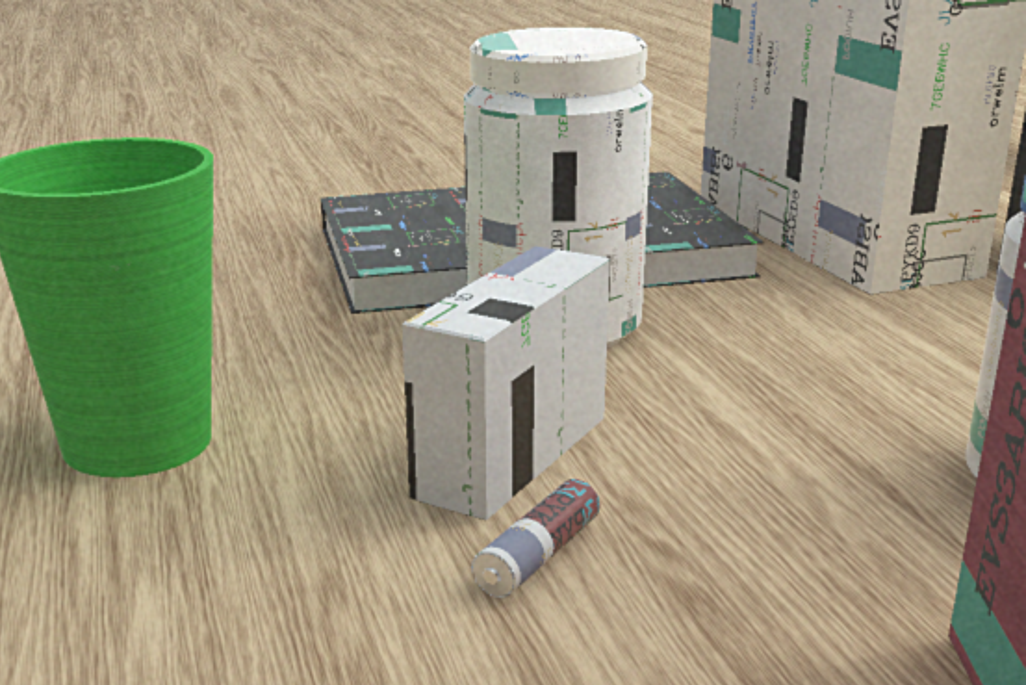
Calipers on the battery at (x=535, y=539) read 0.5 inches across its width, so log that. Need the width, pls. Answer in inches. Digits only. 0.5
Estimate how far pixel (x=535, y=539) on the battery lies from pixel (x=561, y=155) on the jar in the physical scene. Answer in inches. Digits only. 6.1
